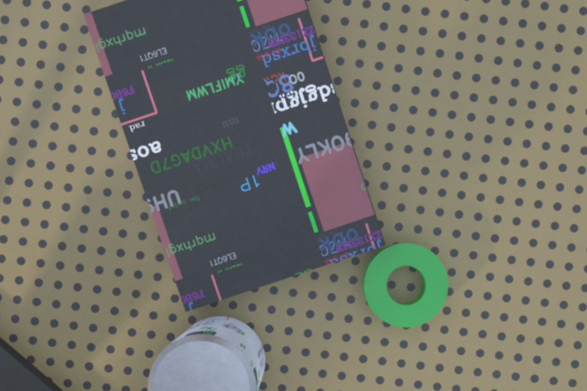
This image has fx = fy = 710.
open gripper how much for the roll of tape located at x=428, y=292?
6.9 cm.

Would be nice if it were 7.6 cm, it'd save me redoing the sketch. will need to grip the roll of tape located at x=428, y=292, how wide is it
6.9 cm.

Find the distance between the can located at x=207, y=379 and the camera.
47.9 cm.

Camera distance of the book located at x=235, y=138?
54.8 cm.

